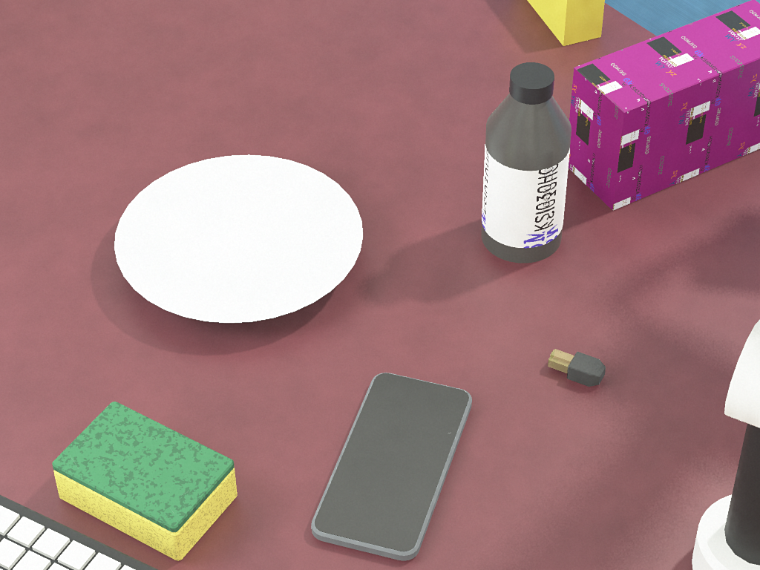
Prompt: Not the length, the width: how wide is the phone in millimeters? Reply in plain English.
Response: About 70 mm.

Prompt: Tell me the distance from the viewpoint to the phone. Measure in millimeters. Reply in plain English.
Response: I'd estimate 1082 mm.

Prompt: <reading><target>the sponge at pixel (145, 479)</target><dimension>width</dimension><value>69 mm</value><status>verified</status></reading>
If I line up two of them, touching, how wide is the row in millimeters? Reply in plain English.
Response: It works out to 138 mm.

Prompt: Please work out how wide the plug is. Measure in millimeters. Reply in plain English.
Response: 20 mm wide.

